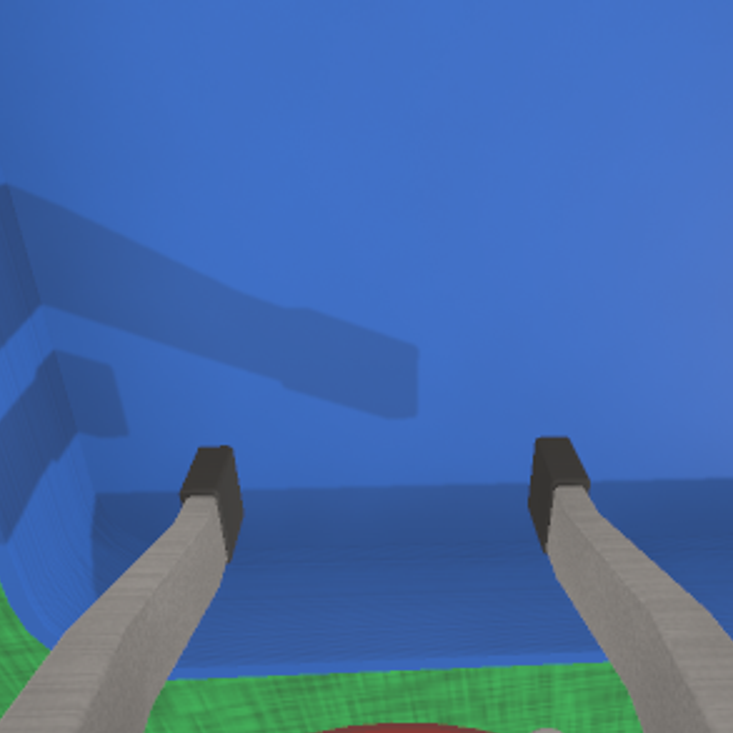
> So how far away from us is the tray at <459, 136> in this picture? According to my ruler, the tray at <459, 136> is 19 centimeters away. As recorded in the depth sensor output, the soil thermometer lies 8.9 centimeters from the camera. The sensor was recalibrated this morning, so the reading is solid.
The depth is 19 centimeters.
